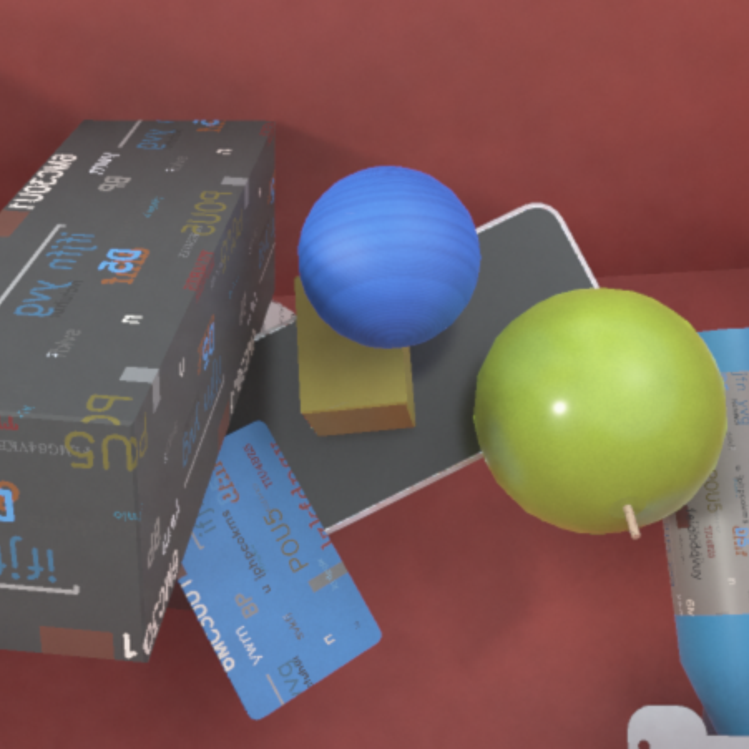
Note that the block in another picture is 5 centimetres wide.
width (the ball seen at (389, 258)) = 5.4 centimetres.
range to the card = 40.8 centimetres.
